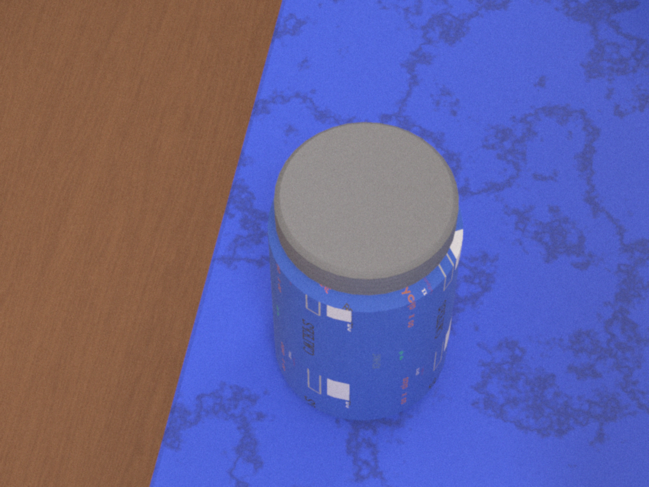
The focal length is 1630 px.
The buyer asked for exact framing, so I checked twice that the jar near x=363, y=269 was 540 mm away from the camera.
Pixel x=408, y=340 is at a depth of 581 mm.
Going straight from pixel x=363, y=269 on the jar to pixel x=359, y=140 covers 51 mm.
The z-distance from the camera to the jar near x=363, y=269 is 540 mm.
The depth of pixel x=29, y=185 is 1825 mm.
